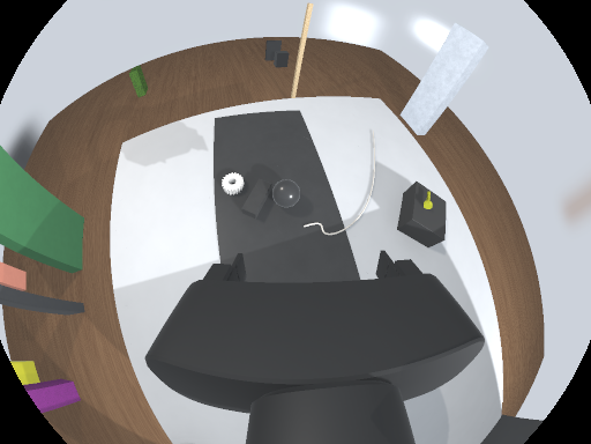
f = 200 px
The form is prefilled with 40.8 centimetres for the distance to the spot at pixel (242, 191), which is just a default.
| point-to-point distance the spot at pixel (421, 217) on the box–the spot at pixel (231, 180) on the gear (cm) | 37.6 |
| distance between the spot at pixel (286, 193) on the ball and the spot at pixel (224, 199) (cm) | 12.1 |
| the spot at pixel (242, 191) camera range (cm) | 36 |
